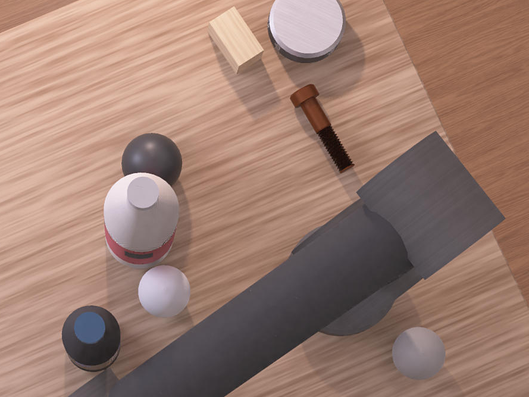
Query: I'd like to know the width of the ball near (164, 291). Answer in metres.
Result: 0.06 m
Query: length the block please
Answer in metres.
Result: 0.06 m
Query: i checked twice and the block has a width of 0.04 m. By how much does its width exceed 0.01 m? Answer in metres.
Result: 0.03 m
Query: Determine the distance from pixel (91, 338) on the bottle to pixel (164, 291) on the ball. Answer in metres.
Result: 0.2 m
